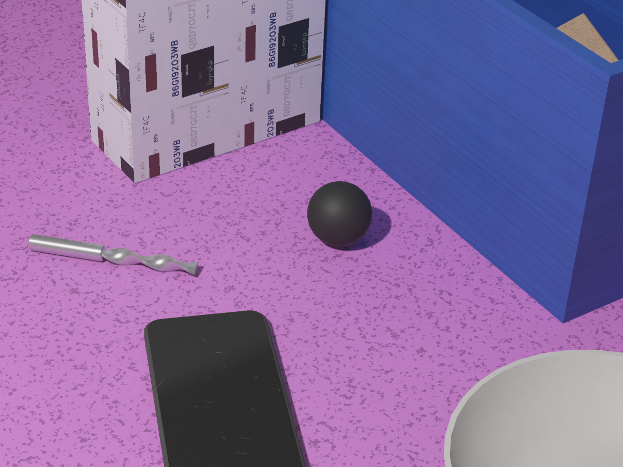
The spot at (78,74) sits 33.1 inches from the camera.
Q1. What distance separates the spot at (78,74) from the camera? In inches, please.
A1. 33.1 inches.

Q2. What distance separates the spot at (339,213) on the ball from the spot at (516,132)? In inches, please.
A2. 3.8 inches.

